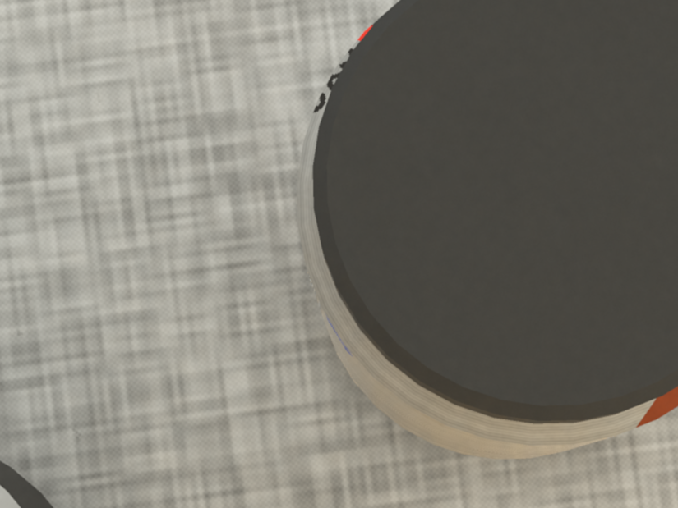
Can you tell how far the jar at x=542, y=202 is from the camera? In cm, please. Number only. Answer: 32
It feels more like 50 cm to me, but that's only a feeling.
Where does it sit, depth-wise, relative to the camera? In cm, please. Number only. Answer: 32
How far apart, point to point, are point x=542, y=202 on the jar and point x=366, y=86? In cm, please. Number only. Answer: 3
